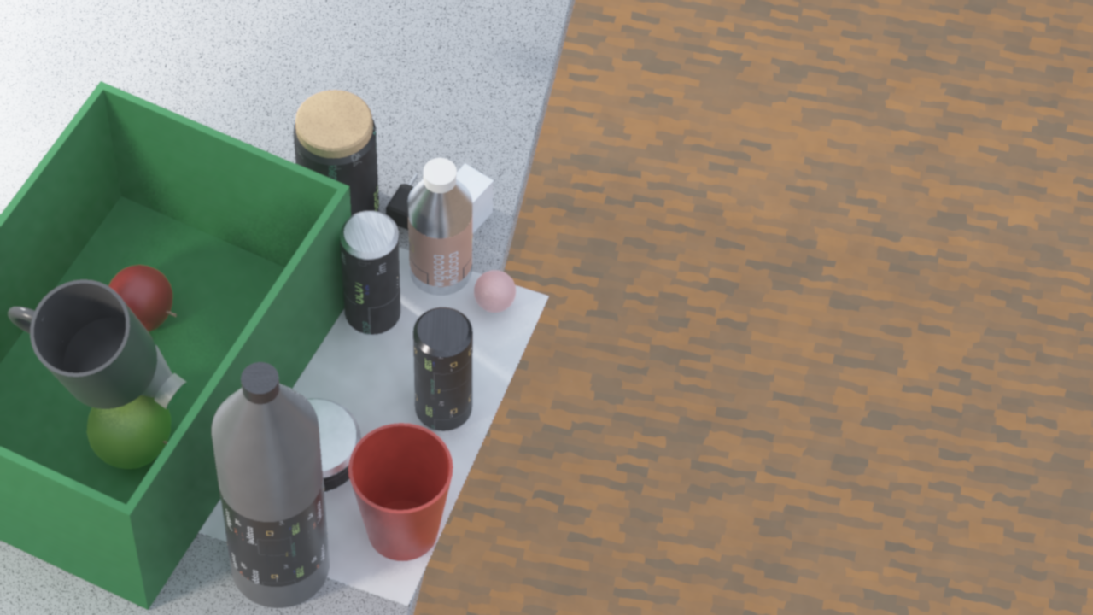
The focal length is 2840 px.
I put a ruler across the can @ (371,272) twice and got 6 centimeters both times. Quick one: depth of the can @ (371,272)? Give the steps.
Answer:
Real span ~ 6.0 cm, as given
Opposite edges: (343, 274), (399, 271)
Apparent span = sqrt((399 - 343)**2 + (274 - 271)**2) = 56 px
Distance = focal length * real span / apparent span = 2840 * 6.0 / 56 = 304.3 cm
